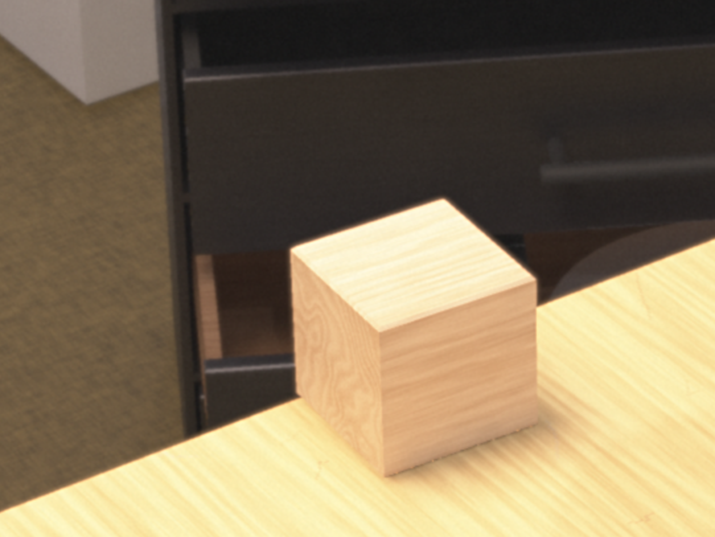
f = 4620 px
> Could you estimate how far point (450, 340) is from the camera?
1020 mm
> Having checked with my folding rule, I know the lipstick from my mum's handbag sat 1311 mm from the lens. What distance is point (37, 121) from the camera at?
2987 mm
